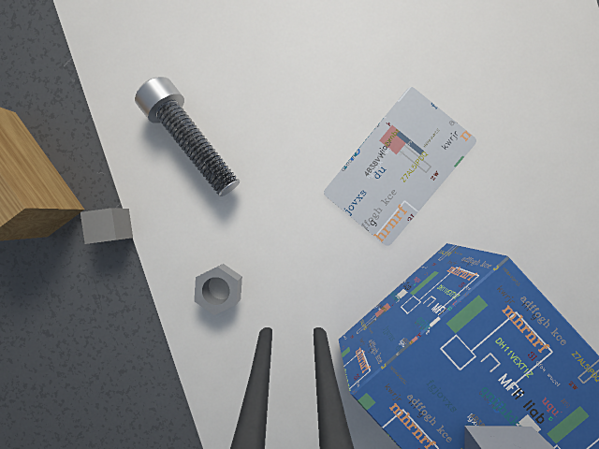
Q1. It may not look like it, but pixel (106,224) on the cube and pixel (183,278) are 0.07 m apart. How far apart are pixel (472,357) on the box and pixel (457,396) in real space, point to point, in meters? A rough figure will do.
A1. 0.02 m

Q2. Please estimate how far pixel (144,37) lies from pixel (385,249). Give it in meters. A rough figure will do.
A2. 0.26 m

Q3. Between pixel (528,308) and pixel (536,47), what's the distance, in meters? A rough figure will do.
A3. 0.21 m

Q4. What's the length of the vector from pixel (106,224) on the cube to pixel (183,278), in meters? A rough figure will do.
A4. 0.07 m

